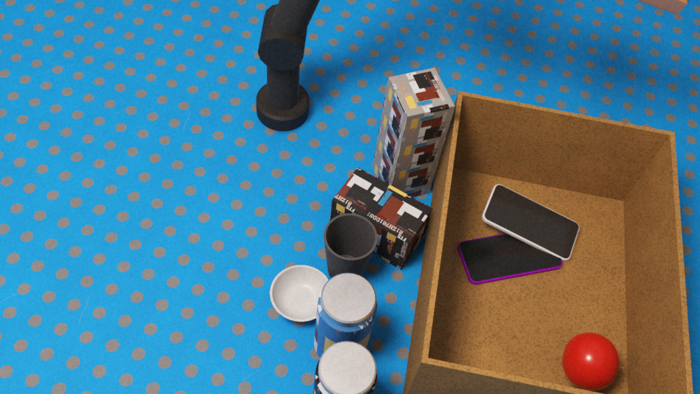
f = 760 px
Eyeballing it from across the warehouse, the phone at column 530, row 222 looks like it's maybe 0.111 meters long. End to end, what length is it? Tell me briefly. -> It comes to about 0.141 meters.
